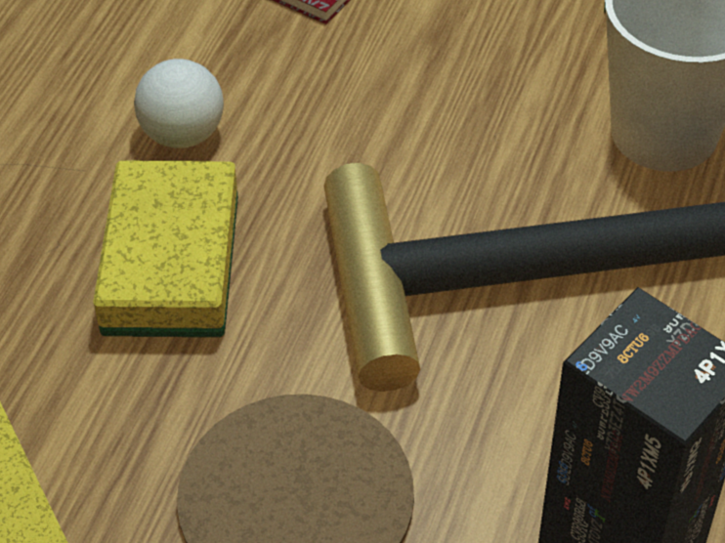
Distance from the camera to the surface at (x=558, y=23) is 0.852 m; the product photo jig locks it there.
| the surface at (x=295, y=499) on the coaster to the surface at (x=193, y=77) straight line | 0.217 m |
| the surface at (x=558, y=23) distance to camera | 0.852 m |
